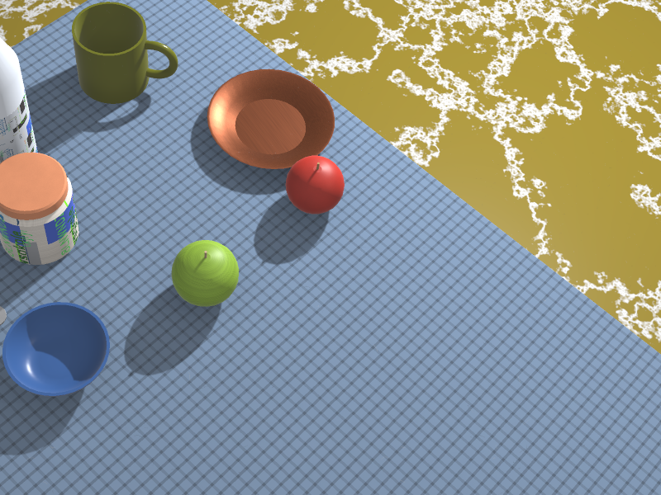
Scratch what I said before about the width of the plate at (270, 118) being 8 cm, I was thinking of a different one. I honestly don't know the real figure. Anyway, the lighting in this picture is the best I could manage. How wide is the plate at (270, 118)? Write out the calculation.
Depth ≈ 122.8 cm
Opposite edges: (207, 119), (334, 119)
Apparent size = 334 − 207 = 127 px
Focal length ≈ 1080 px
Real size = depth × apparent size ÷ focal length = 122.8 × 127 ÷ 1080 = 14.4 cm
